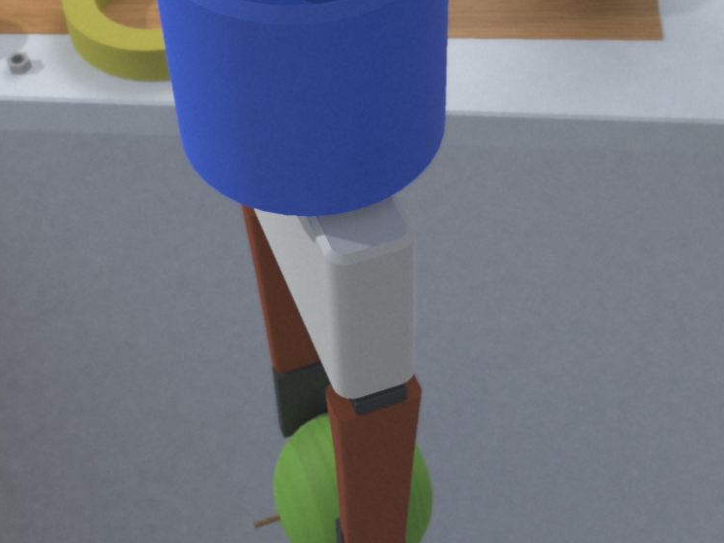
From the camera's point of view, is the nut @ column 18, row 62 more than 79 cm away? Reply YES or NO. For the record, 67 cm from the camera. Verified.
NO
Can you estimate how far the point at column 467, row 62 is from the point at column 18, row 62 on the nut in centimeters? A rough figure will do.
21 cm
